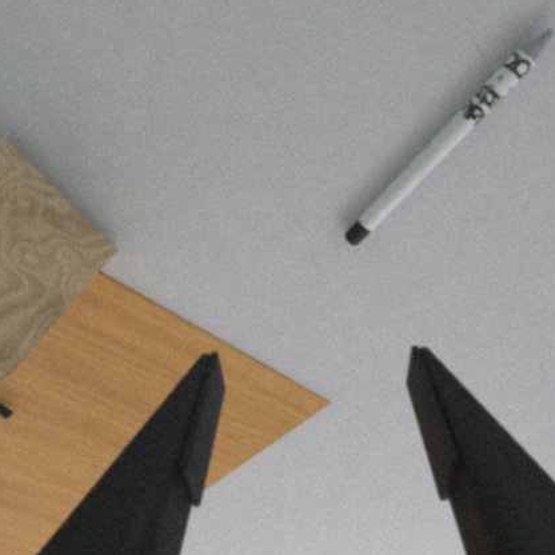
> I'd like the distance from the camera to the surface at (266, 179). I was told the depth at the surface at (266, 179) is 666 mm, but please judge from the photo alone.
Approximately 138 mm.
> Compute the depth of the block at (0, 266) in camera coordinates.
Approximately 120 mm.
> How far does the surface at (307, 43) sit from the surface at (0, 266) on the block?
Approximately 119 mm.
